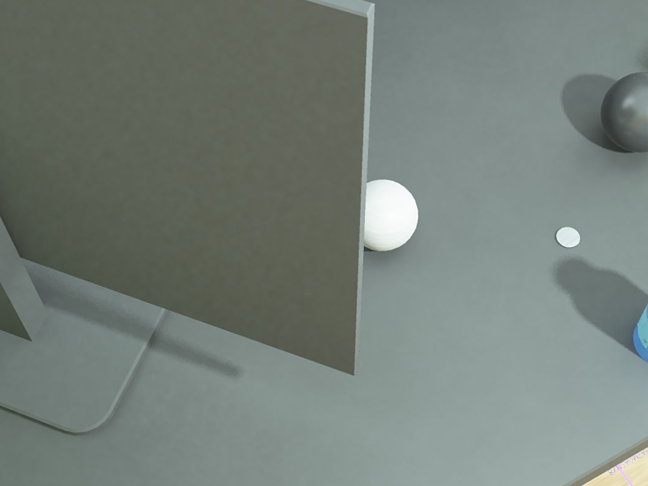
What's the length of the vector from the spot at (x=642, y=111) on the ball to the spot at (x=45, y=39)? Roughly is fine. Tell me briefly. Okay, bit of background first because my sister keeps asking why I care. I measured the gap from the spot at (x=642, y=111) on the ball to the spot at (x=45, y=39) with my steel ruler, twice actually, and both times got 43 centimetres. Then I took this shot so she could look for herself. According to the information above, 43 centimetres.
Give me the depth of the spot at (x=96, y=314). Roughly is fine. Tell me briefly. 70 centimetres.
